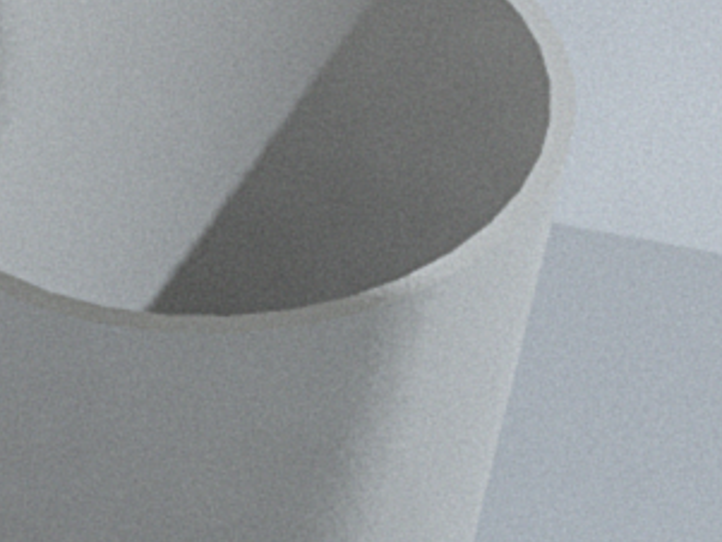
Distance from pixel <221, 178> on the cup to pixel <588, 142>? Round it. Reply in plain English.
Straight line: 10 cm.
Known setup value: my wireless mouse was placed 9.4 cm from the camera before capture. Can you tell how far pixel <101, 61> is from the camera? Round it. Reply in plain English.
Roughly 50 cm.
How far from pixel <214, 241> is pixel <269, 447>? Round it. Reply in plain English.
It comes to 8 cm.
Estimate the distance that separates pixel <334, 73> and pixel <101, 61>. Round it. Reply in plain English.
Roughly 3 cm in a straight line.
